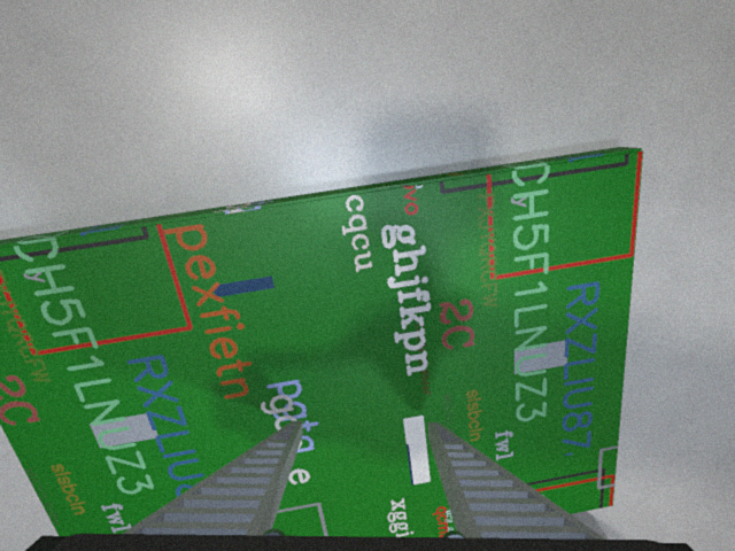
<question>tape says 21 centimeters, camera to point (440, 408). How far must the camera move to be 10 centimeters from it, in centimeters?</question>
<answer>11</answer>
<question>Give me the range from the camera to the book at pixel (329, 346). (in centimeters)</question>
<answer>19.2</answer>
